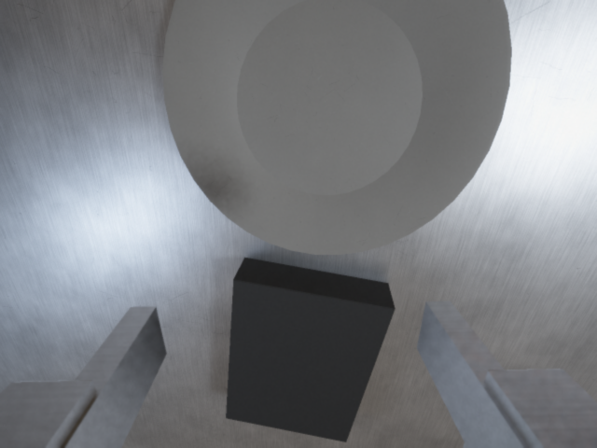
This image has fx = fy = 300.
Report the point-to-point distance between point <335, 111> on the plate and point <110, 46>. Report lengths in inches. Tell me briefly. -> About 6.6 inches, straight-line.
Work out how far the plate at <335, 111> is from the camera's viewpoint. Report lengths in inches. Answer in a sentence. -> Its depth is about 8.5 inches.
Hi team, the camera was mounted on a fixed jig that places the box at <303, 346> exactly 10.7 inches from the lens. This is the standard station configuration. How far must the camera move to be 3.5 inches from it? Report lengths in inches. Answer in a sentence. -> That would be 7.2 inches.
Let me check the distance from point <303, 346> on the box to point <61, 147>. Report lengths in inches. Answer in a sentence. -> It comes to 10.7 inches.
